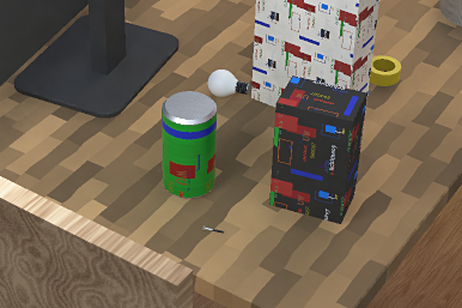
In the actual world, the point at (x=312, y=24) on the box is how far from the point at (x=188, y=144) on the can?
0.8 ft.
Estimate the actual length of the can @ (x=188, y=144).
0.4 ft.
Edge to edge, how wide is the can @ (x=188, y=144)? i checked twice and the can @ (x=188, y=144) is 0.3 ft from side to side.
0.3 ft.
